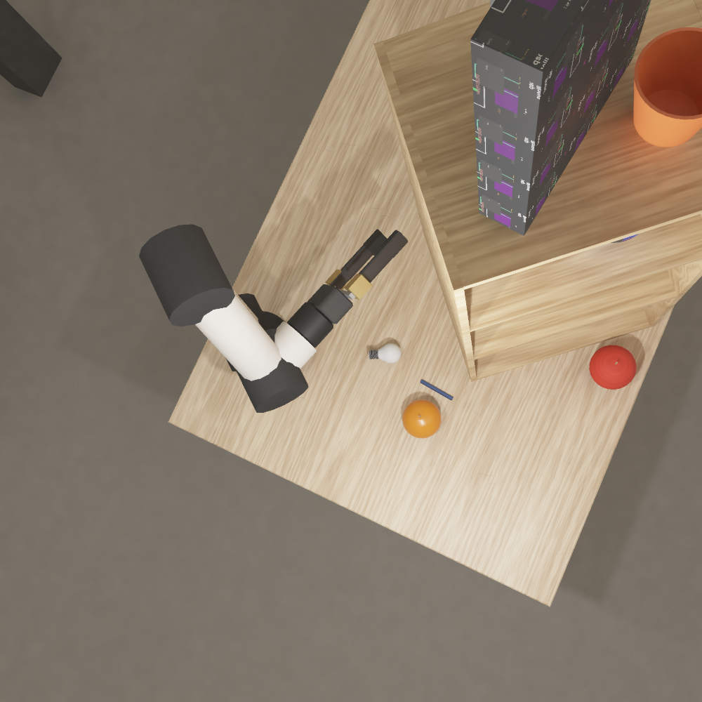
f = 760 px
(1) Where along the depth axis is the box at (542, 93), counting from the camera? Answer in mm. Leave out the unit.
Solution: 458
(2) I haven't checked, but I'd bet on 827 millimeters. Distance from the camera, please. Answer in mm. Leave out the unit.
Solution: 458
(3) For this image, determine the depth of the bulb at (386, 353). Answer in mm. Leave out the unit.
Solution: 1258
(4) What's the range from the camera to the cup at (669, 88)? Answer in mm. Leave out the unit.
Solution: 696
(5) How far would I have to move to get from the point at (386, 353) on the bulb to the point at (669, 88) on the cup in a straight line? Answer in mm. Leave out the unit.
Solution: 656
